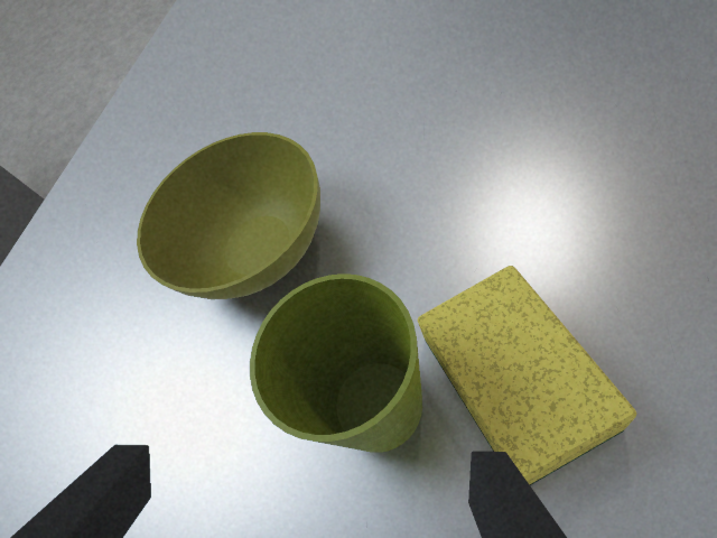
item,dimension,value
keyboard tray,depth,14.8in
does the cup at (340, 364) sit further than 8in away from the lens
yes
